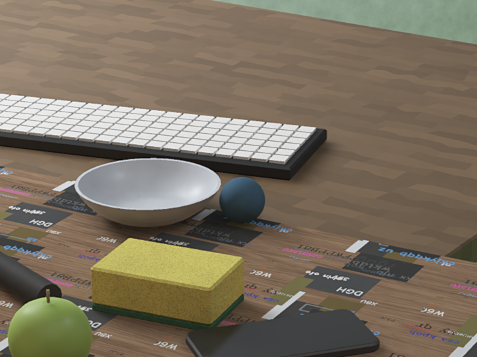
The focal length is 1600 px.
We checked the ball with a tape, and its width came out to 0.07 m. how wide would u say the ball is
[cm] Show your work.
Real size = 7.0 cm (given)
There's nothing to calculate: the width is 7.0 cm.
